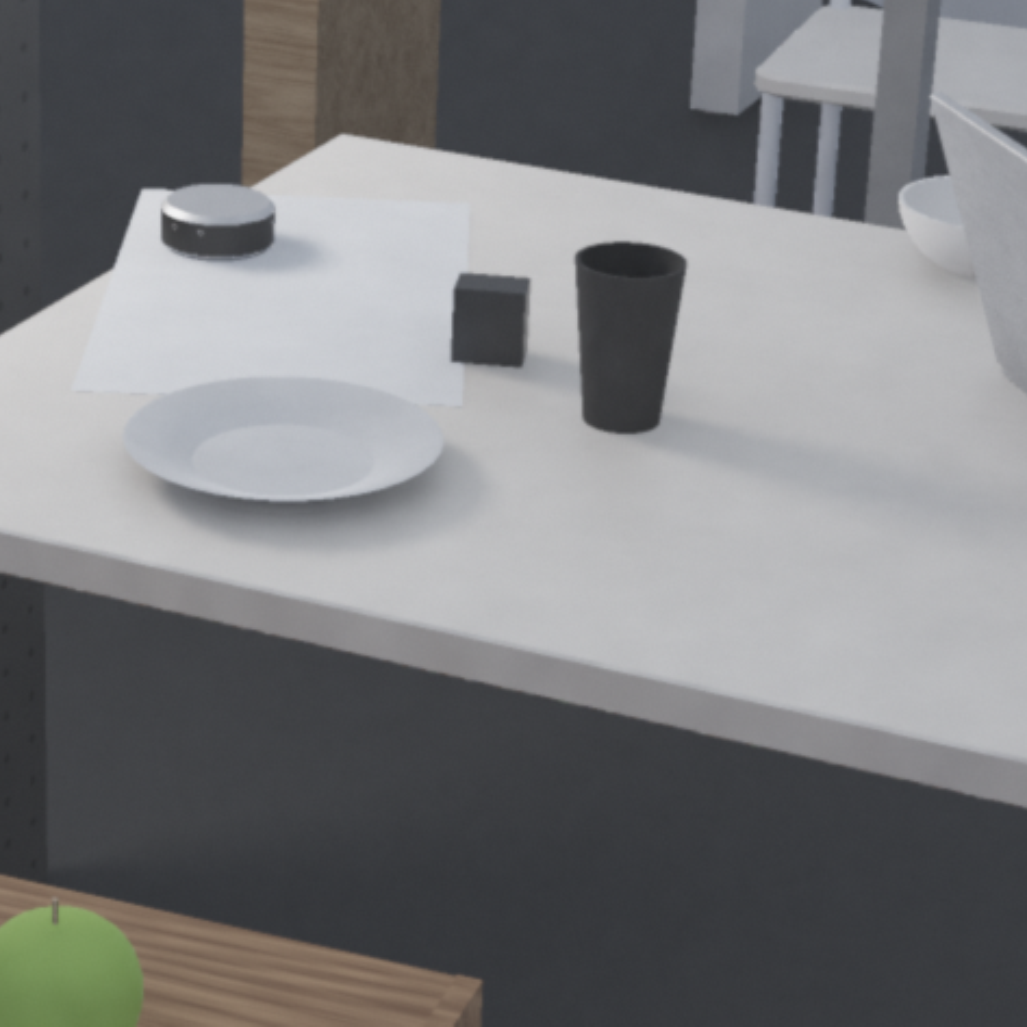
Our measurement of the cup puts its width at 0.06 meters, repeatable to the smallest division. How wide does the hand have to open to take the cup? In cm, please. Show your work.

Actual size ≈ 6.0 cm, as given
Answer: 6.0 cm
